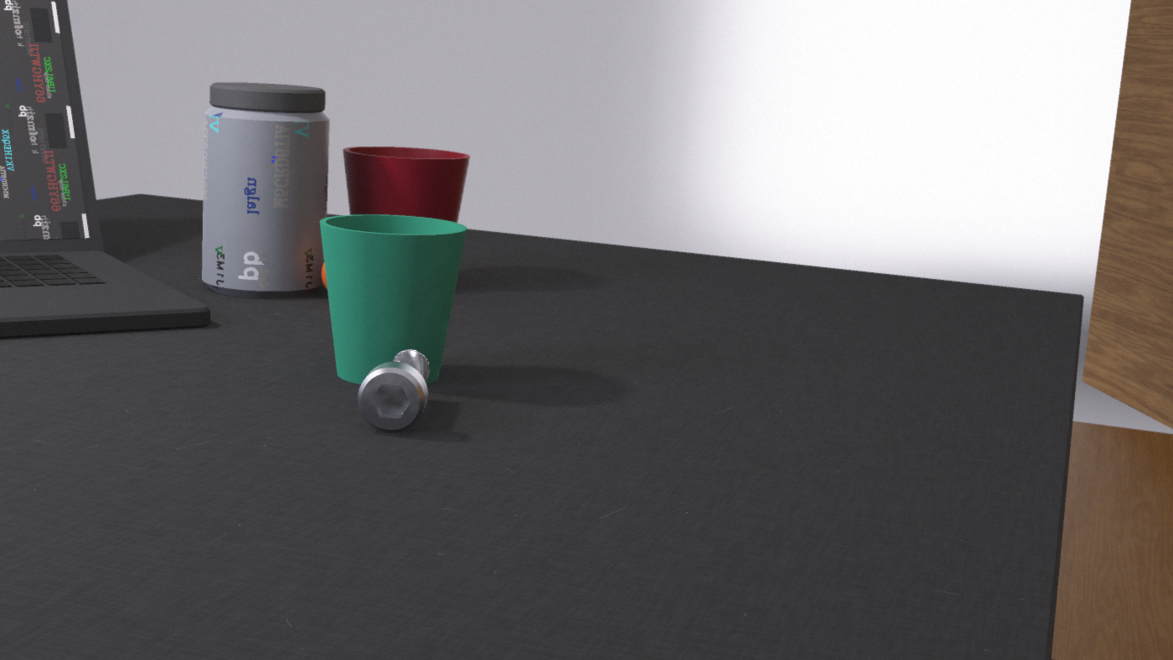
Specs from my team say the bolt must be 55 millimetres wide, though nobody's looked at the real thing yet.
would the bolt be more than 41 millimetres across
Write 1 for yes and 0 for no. 0
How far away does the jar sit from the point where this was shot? about 997 millimetres
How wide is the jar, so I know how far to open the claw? about 80 millimetres
